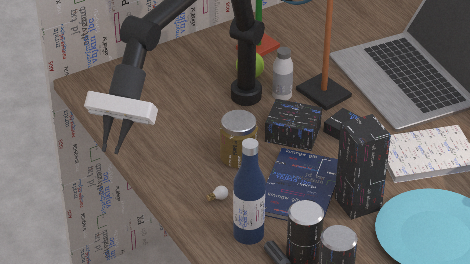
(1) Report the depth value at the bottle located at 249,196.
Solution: The scene depth at the bottle located at 249,196 is 6.8 feet.
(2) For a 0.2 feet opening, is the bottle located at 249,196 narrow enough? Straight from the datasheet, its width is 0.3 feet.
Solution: no
